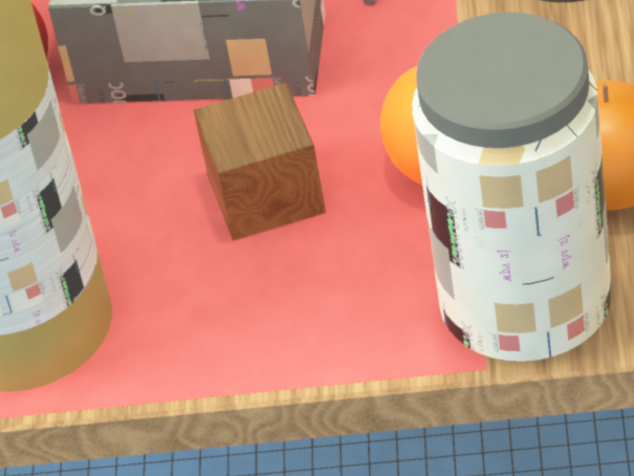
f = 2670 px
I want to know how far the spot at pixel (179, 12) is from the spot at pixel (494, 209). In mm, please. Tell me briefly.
About 259mm.
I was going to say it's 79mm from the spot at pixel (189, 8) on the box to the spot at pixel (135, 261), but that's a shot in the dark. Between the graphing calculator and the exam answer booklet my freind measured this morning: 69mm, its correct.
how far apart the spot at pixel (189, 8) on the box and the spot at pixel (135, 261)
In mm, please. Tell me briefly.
Straight line: 133mm.
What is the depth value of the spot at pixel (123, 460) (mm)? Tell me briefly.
Roughly 2077mm from the viewpoint.
